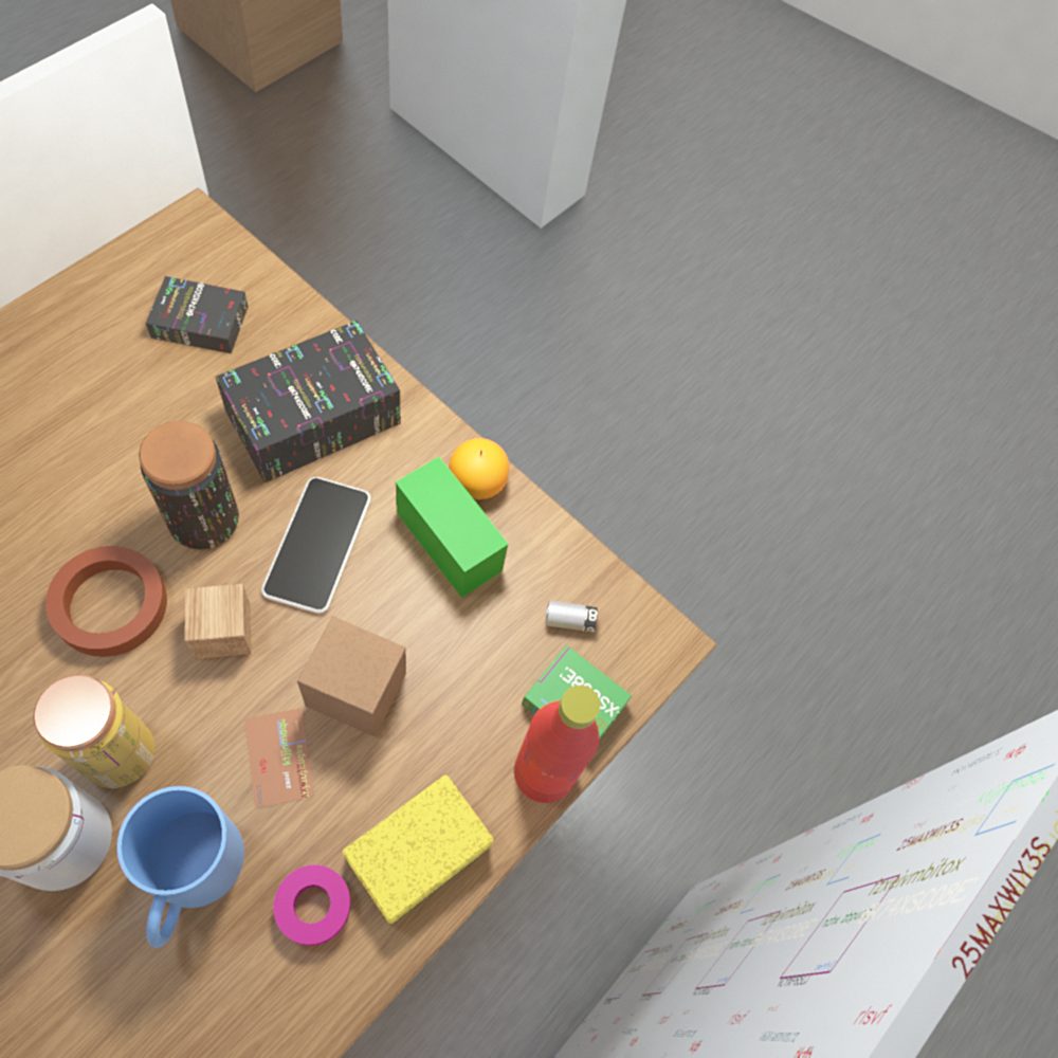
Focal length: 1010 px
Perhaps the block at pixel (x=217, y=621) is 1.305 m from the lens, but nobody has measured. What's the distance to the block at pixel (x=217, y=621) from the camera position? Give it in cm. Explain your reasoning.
True span ~ 5.9 cm
Opposite edges: (185, 624), (250, 618)
Span in the image = sqrt((250 - 185)**2 + (624 - 618)**2) = 65 px
Distance = focal length * true span / span in the image = 1010 * 5.9 / 65 = 91.7 cm
